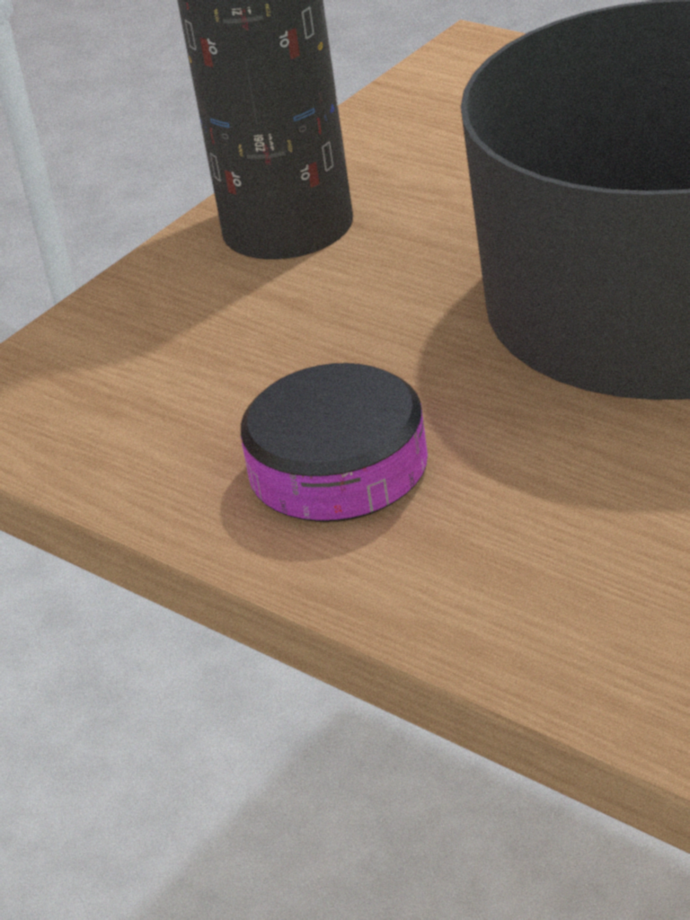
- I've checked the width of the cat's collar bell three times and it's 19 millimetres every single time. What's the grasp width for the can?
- approximately 83 millimetres
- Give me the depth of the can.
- approximately 864 millimetres
